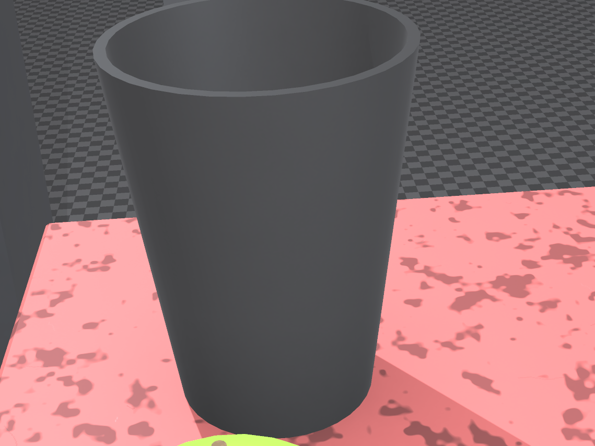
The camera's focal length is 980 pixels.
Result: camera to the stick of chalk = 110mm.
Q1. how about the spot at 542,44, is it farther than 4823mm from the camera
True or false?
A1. false

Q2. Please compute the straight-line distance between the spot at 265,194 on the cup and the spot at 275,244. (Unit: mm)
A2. approx. 14mm

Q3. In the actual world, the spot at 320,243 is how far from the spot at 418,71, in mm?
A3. approx. 2942mm

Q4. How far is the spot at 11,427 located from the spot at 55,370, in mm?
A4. approx. 27mm

